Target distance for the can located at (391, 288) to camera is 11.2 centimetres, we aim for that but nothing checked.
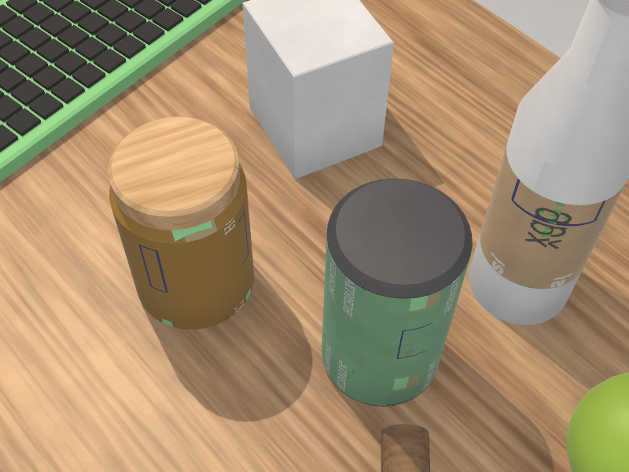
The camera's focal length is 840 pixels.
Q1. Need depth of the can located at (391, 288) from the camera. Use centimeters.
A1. 36.3 centimetres.

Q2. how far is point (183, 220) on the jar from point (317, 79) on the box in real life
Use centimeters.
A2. 13.6 centimetres.

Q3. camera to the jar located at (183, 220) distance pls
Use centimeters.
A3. 40 centimetres.

